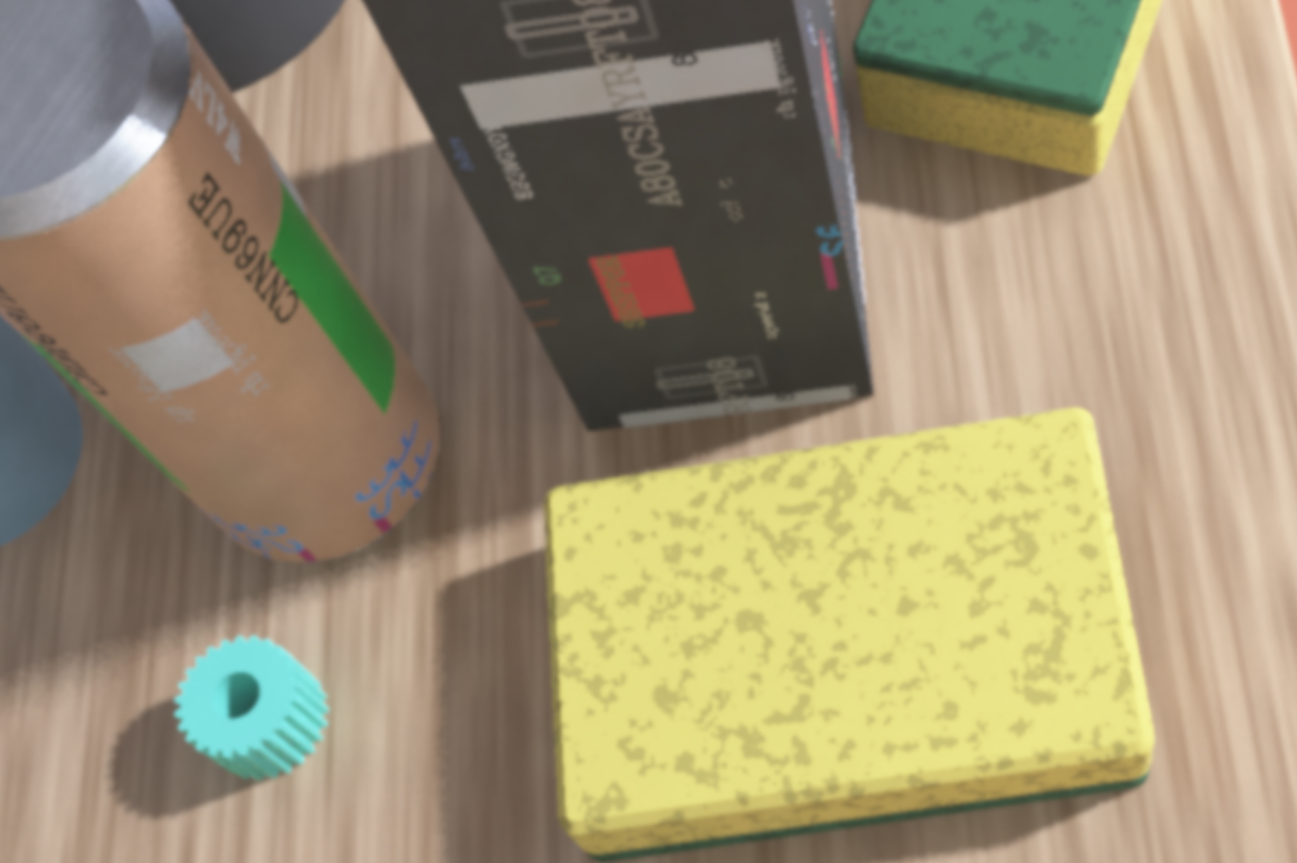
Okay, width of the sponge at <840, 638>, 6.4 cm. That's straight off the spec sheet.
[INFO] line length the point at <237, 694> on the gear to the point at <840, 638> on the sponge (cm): 11
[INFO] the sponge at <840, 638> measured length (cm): 9.5
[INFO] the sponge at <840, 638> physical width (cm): 6.4
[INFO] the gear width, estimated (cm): 2.5
